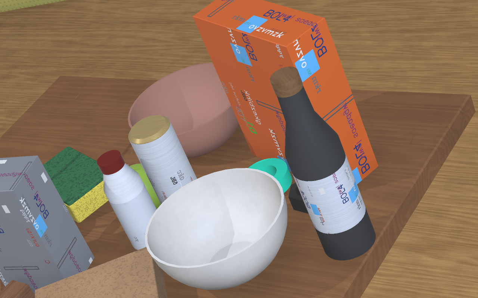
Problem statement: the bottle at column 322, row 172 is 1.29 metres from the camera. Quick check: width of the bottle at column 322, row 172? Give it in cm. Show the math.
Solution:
Distance from the camera = 129.0 cm (from the question)
Edges: (292, 173), (344, 152)
Span in the image = sqrt((344 - 292)^2 + (173 - 152)^2) = 56 px
Focal length ≈ 1230 px
True span = distance from the camera * span in the image / focal length = 129.0 * 56 / 1230 = 5.9 cm
